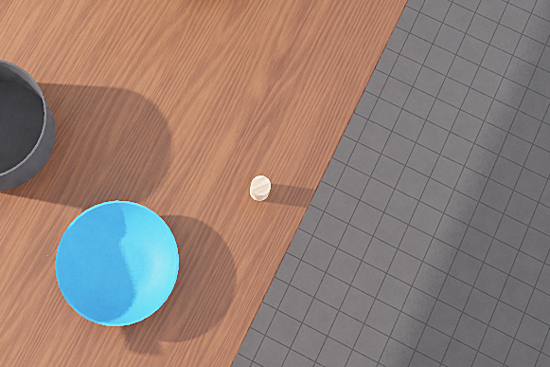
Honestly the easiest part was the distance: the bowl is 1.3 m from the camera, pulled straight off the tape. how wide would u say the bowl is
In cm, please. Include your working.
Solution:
Distance from the camera ≈ 130.0 cm (as stated)
Edge pixels: (56, 263), (178, 263)
Size in the image = 178 - 56 = 122 px
Focal length ≈ 950 px
Physical size = distance from the camera × size in the image / focal length = 130.0 × 122 / 950 = 16.7 cm
